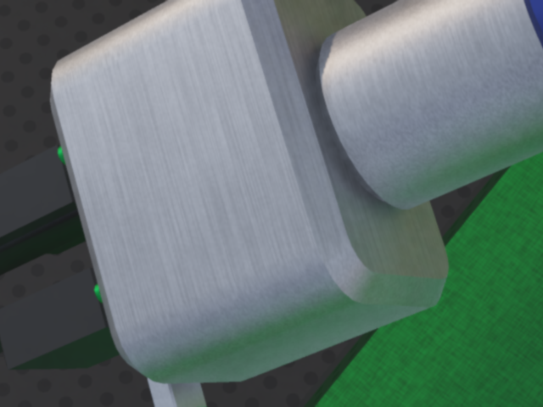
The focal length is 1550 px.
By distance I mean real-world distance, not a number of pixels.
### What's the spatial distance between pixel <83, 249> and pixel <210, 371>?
About 0.275 m, straight-line.

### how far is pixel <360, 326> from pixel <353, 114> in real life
My estimate is 0.053 m.

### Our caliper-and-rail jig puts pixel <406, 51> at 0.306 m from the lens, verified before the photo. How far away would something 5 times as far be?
Going by the figure you gave, it's 1.53 m.

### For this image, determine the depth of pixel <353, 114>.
That's 0.311 m.

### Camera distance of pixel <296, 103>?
0.313 m from the camera.

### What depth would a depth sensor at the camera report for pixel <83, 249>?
It's 0.595 m away.

